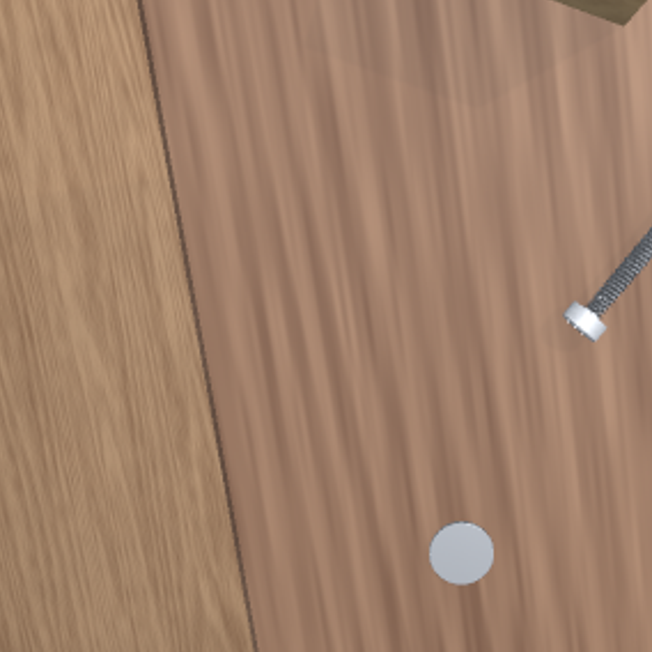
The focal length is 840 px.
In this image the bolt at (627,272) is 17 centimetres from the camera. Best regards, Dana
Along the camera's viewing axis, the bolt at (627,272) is 17 centimetres out.
